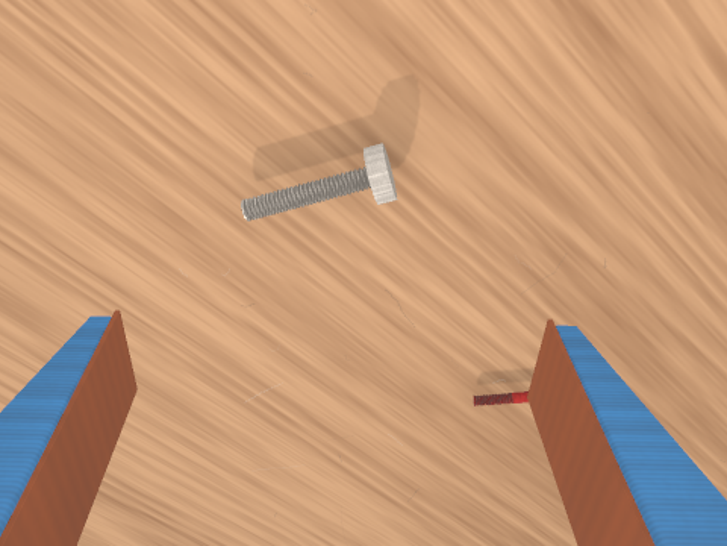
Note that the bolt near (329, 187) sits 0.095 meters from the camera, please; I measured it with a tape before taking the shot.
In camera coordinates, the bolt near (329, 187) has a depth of 0.095 meters.
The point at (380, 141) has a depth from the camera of 0.097 meters.
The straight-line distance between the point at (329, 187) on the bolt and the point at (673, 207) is 0.057 meters.
